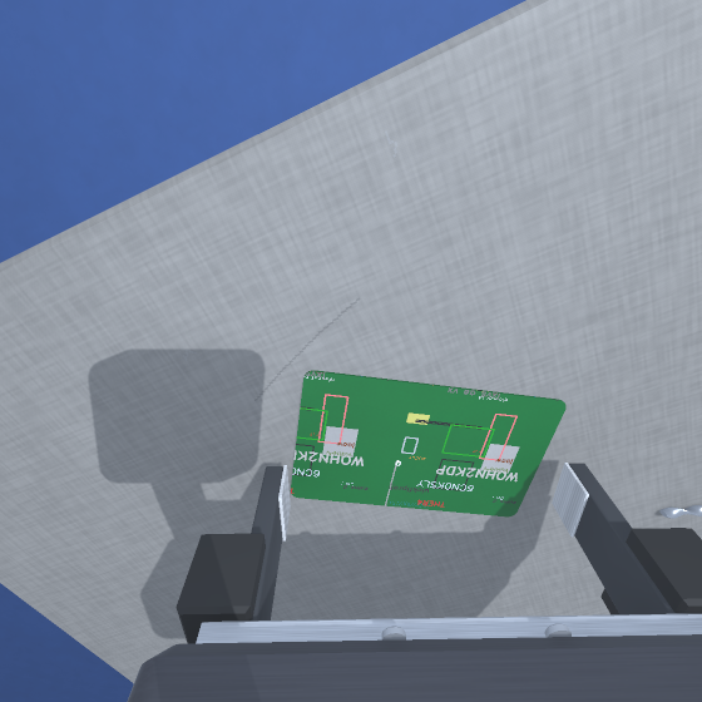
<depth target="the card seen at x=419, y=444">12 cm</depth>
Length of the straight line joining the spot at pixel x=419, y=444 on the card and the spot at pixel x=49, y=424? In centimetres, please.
10.3 cm.

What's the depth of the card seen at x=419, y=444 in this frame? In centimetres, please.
12 cm.

